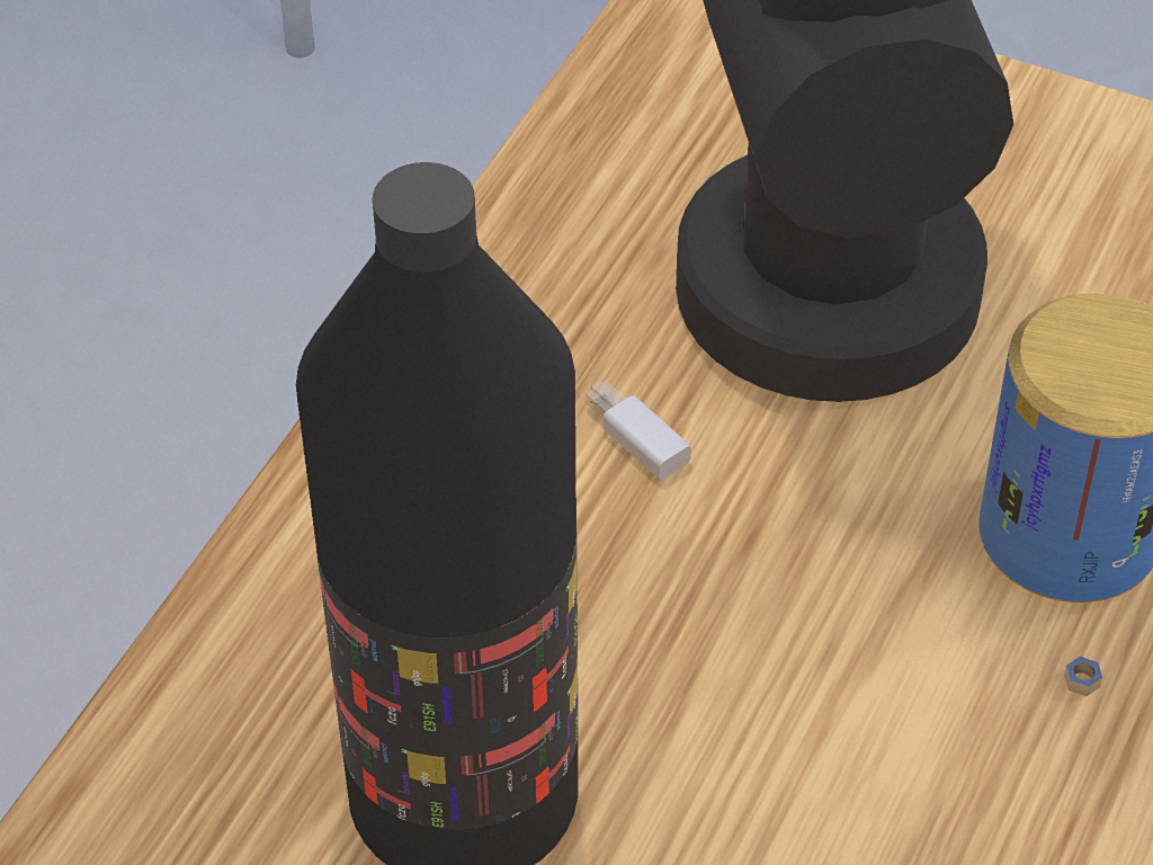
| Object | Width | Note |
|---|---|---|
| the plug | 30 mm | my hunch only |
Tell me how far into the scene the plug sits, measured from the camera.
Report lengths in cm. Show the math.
Actual size ~ 2.0 cm
Edges: (621, 444), (652, 411)
Apparent size = sqrt((652 - 621)**2 + (444 - 411)**2) = 45 px
Focal length ~ 2610 px
Depth = focal length * actual size / apparent size = 2610 * 2.0 / 45 = 116.0 cm
